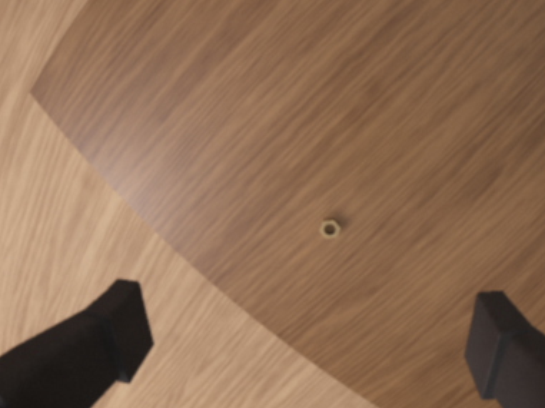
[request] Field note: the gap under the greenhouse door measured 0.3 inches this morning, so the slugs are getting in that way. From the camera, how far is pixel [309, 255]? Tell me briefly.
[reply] The distance from the camera to pixel [309, 255] is 8.6 inches.
